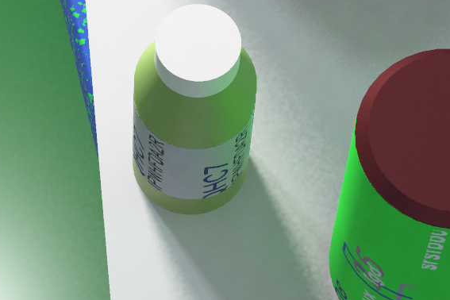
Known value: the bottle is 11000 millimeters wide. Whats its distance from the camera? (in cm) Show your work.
11000 millimeters can't be right, so I'll go by the picture.
Actual size ≈ 4.3 cm
Edges: (133, 106), (253, 112)
Size in pixels = √((253 − 133)² + (112 − 106)²) = 120 px
Focal length ≈ 2560 px
Distance from the camera = focal length × actual size ÷ size in pixels = 2560 × 4.3 ÷ 120 = 91.7 cm
